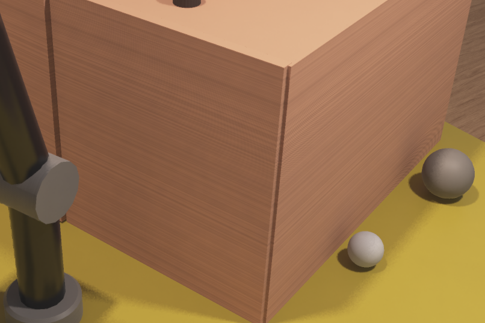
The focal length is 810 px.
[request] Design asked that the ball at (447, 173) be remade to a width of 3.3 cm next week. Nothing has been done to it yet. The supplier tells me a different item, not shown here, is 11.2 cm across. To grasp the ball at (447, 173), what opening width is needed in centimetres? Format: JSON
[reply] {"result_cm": 6.9}
